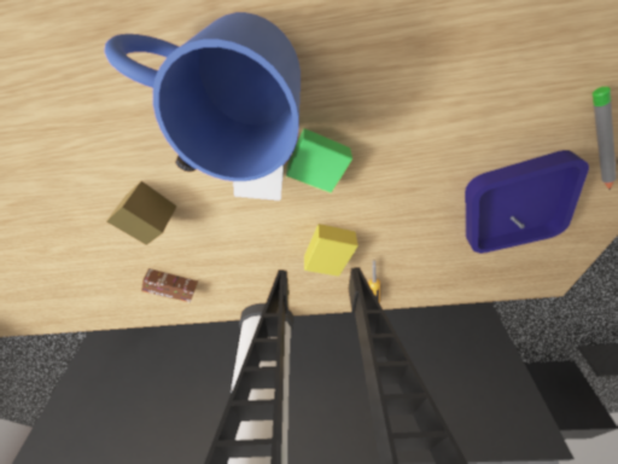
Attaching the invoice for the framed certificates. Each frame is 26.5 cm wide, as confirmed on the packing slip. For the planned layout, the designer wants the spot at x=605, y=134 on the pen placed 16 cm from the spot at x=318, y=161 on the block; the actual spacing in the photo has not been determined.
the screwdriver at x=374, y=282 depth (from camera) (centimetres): 39.6
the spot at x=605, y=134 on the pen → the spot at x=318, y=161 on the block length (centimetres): 25.1
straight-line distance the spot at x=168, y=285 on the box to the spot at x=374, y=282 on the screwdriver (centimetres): 28.4
